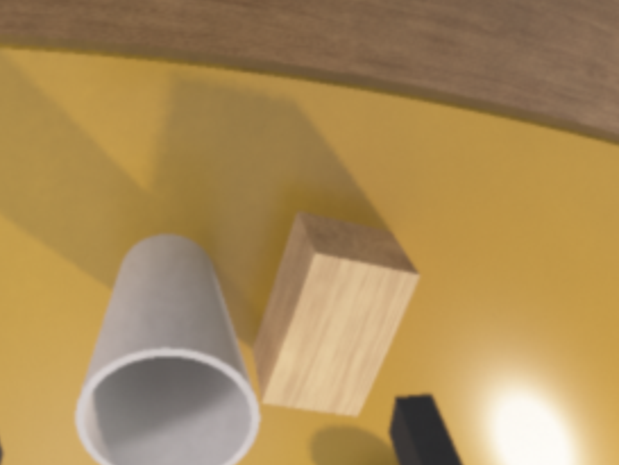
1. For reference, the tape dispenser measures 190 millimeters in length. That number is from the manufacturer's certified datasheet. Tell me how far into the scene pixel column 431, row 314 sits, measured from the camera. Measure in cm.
I'd say 37.9 cm.
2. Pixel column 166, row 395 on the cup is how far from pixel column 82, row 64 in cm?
Somewhere around 15.3 cm.
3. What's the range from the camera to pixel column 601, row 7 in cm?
It's about 128.5 cm away.
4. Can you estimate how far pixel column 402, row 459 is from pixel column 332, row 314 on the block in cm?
Straight line: 17.1 cm.
